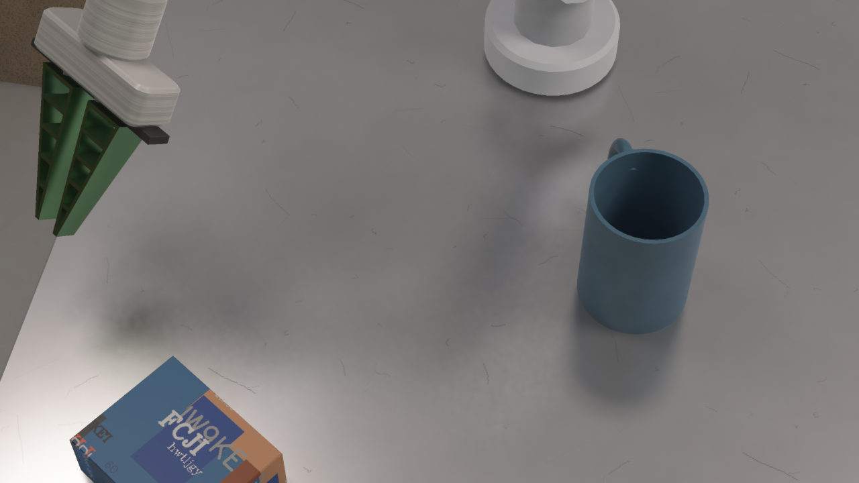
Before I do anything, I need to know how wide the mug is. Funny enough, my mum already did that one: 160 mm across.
160 mm
